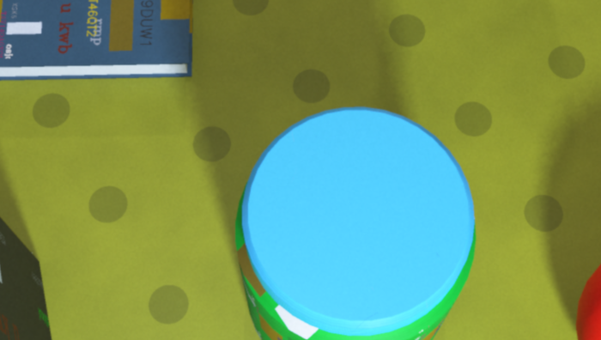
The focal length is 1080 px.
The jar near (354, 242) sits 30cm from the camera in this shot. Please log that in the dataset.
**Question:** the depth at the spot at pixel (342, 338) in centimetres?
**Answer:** 30.6 centimetres

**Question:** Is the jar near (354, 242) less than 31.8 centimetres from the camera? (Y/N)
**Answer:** Y

